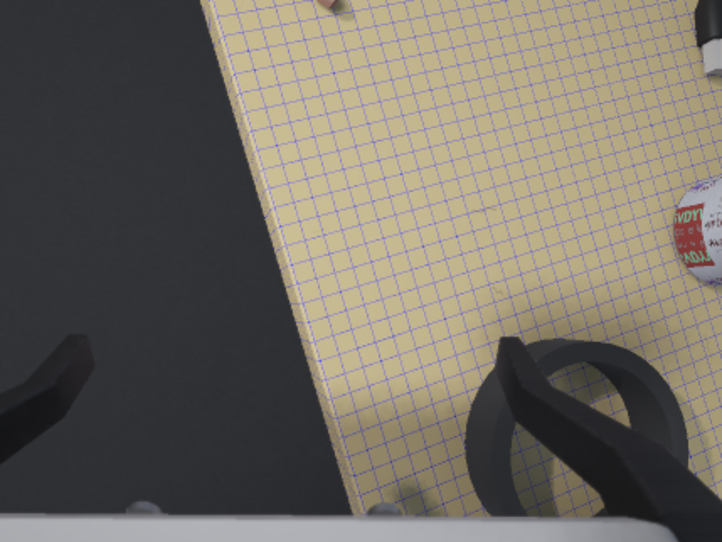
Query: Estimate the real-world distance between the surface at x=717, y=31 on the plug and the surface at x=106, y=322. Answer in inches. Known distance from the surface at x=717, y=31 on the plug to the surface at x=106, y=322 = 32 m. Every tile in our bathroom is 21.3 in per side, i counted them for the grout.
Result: It looks closer to 31.9 in, so I'd double-check that 32 m.
